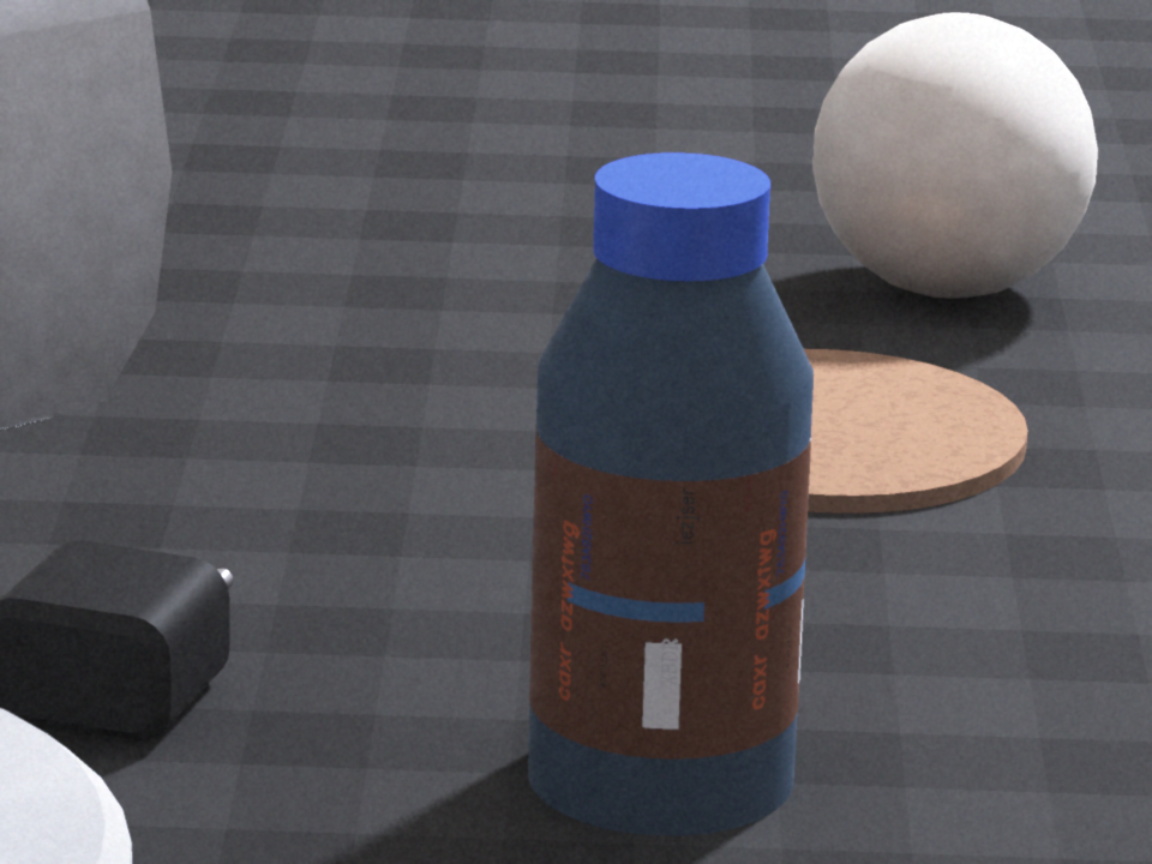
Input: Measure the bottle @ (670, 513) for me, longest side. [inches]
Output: 4.7 inches
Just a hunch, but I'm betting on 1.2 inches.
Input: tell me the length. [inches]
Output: 4.7 inches
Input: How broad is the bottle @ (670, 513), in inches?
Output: 1.9 inches
